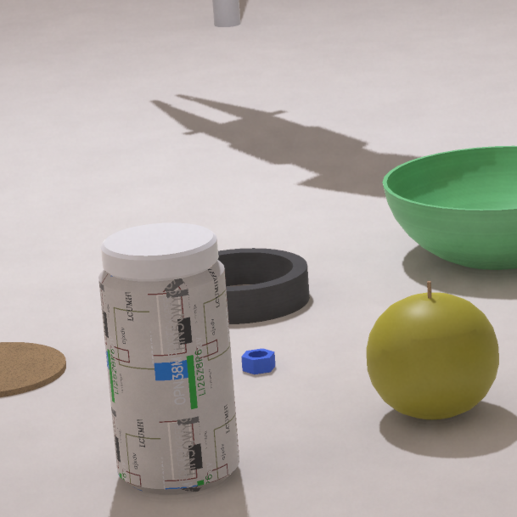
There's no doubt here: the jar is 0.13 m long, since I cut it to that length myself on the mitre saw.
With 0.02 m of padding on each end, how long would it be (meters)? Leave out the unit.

0.17

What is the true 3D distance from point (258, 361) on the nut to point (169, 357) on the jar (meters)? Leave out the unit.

0.18

